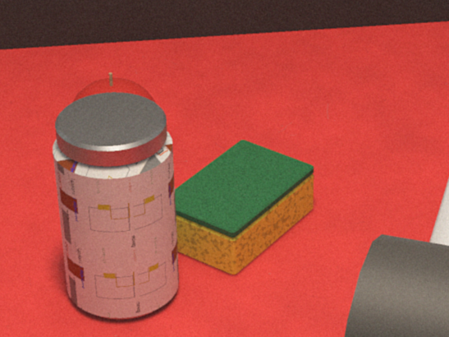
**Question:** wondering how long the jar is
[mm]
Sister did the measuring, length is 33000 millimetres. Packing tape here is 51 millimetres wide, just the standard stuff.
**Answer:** About 147 millimetres, going by the photo. Is 33000 millimetres a typo?

